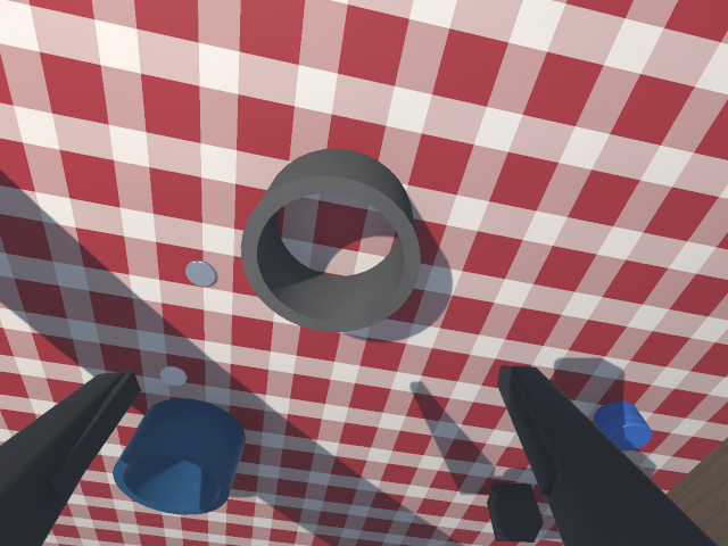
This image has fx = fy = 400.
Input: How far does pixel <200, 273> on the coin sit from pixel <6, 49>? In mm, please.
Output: approx. 148 millimetres
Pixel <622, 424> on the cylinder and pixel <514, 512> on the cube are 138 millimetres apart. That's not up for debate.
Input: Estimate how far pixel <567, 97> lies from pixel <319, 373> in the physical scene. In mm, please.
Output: approx. 257 millimetres
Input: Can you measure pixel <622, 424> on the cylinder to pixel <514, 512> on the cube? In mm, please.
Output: 138 millimetres
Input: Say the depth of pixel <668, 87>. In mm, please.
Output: approx. 210 millimetres
